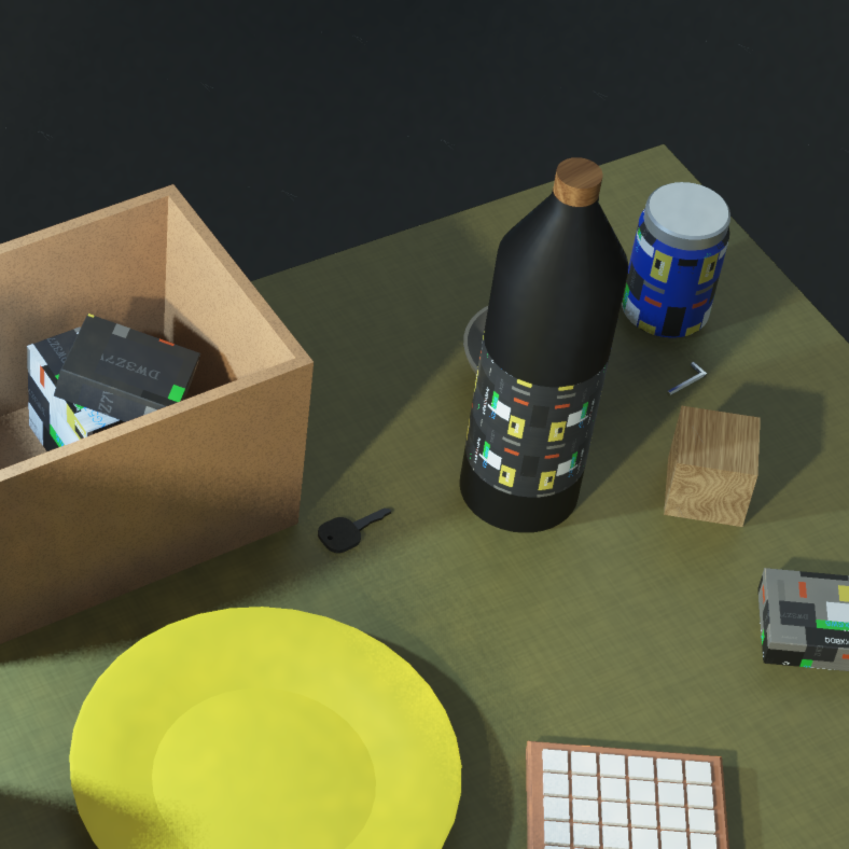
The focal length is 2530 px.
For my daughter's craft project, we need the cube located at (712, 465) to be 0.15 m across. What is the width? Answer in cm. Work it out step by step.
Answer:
Distance ≈ 181.5 cm
Opposite edges: (668, 459), (756, 473)
Apparent span = √((756 − 668)² + (473 − 459)²) = 89 px
Physical span = distance × apparent span / focal length = 181.5 × 89 / 2530 = 6.4 cm
